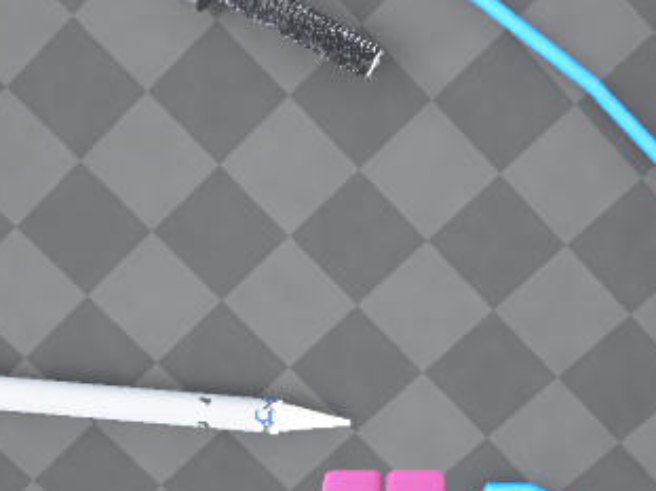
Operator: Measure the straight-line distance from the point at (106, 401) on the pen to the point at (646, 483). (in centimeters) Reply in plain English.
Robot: I'd say 15.3 cm.
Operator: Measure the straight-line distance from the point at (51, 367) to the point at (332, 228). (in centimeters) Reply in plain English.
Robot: Roughly 9 cm in a straight line.
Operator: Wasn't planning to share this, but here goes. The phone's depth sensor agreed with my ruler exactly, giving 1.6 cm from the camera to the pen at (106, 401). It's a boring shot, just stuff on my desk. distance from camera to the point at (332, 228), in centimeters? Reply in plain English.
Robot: 25.8 cm.
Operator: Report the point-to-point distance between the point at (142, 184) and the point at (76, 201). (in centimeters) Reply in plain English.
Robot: My estimate is 1.9 cm.
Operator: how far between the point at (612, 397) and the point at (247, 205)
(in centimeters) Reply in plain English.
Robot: About 11.4 cm, straight-line.
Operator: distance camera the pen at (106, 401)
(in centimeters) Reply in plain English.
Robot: Roughly 26.6 cm. The 1.6 cm figure must have the wrong number or unit.
